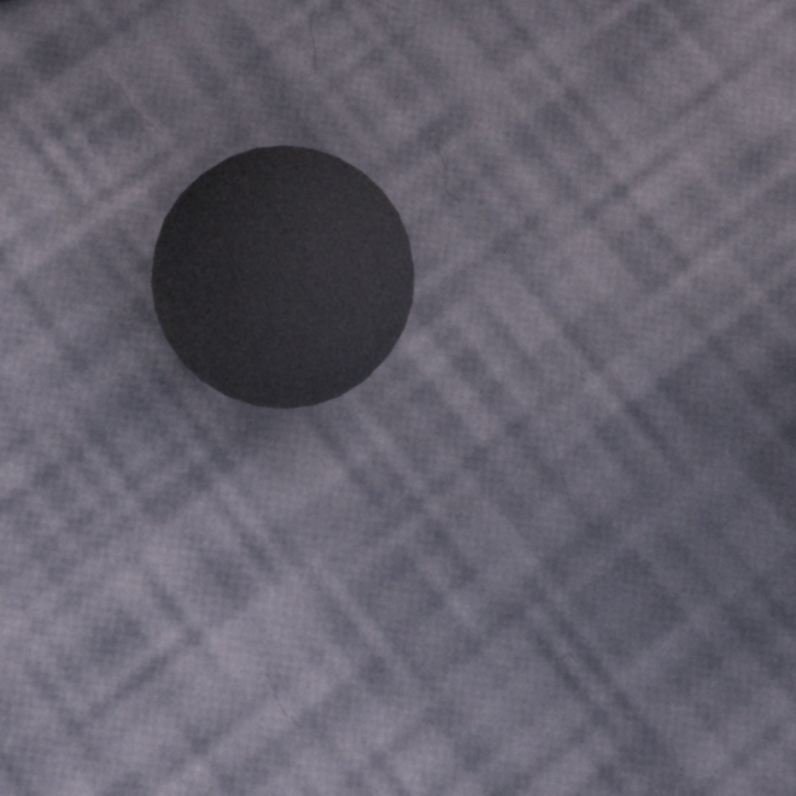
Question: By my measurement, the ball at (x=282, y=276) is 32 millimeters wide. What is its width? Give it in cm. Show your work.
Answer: Real size ~ 3.2 cm (as stated)
There's nothing to calculate: the width is 3.2 cm.
